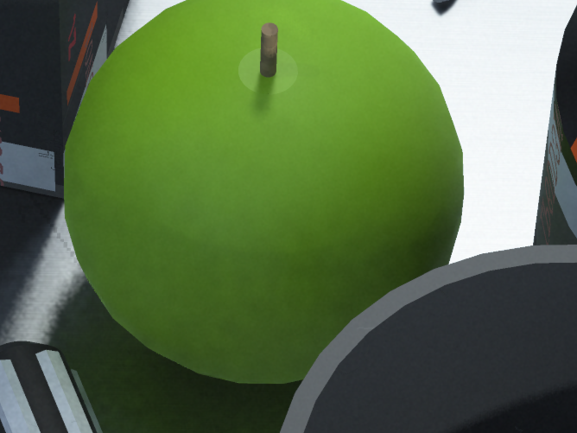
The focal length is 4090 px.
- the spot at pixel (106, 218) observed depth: 0.62 metres
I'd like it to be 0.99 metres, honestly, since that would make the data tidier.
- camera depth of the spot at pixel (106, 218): 0.62 metres
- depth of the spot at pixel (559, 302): 0.56 metres
